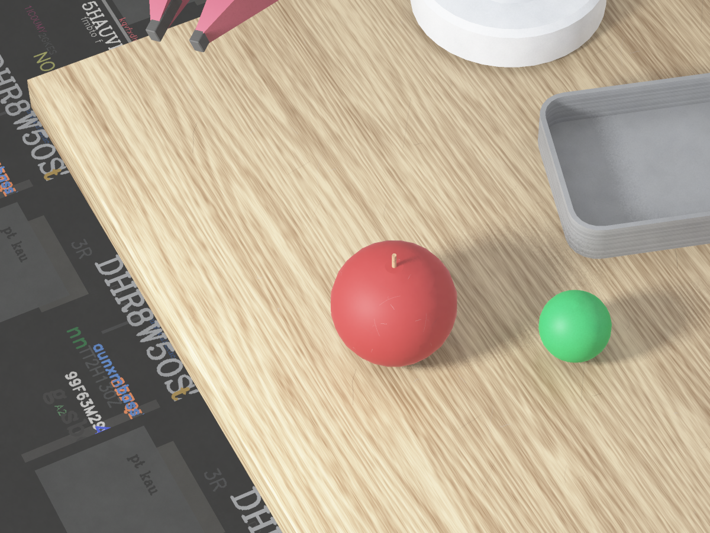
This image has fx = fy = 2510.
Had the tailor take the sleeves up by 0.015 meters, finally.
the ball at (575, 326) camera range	1.46 meters
